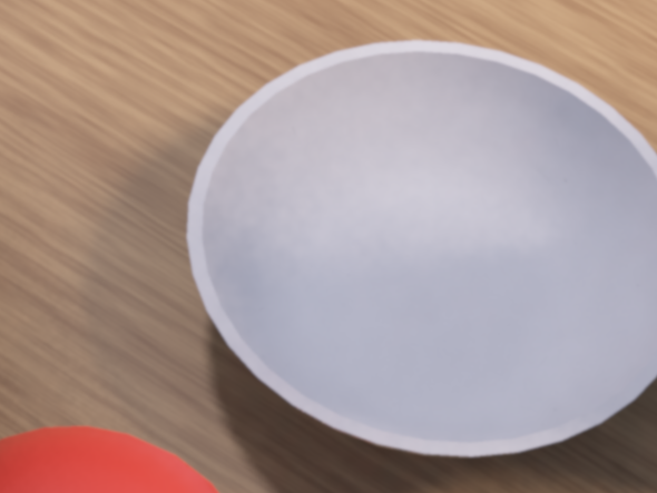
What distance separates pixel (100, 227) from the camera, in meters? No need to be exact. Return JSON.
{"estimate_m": 0.51}
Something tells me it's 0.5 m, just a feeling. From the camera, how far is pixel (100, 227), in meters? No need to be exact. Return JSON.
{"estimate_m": 0.51}
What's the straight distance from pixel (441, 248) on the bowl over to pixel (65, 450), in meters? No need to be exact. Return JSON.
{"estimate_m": 0.13}
